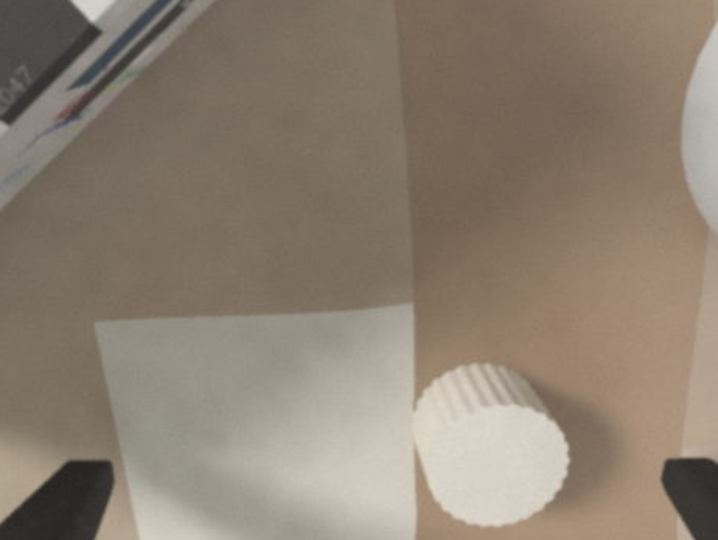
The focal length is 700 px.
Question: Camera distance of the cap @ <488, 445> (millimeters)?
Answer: 103 mm.

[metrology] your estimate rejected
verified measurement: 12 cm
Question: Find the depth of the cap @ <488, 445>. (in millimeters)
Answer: 120 mm.

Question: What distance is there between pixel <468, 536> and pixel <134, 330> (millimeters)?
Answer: 79 mm.

